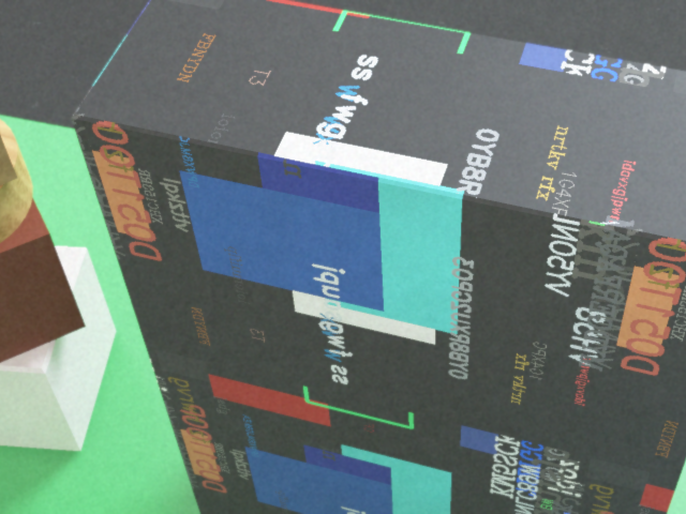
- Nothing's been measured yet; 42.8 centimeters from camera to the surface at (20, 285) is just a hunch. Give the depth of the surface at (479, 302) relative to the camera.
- about 29.5 centimeters
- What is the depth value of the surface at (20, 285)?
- about 41.5 centimeters
